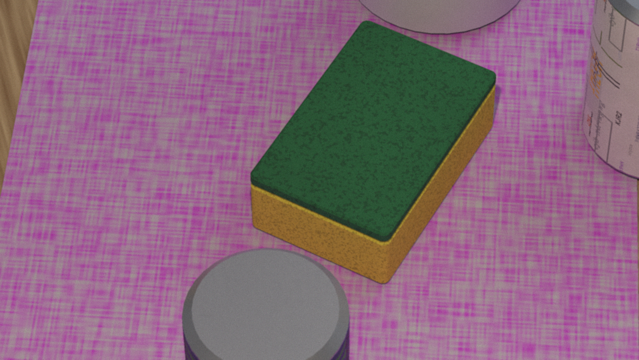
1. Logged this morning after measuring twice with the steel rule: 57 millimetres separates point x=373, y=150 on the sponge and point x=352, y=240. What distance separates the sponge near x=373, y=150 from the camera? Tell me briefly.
1455 millimetres from the camera.
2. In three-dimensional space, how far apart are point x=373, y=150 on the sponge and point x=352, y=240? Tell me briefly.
Straight line: 57 millimetres.
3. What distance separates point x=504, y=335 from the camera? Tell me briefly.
1433 millimetres from the camera.
